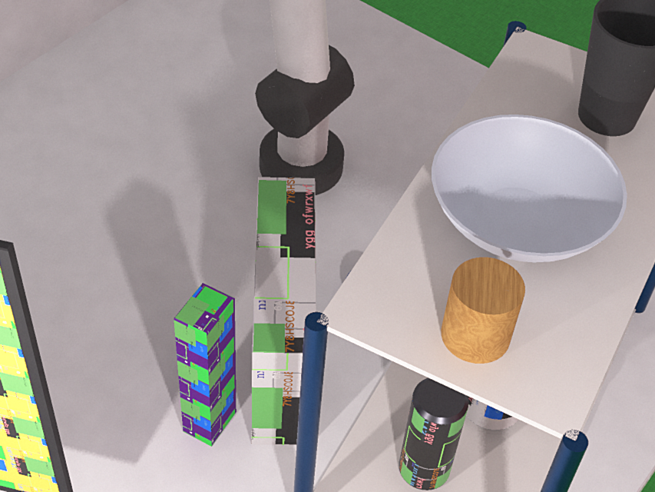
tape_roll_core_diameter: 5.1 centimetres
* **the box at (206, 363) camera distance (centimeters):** 104.7
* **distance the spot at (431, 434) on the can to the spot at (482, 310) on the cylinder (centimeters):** 27.3
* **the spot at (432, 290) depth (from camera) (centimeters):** 90.1
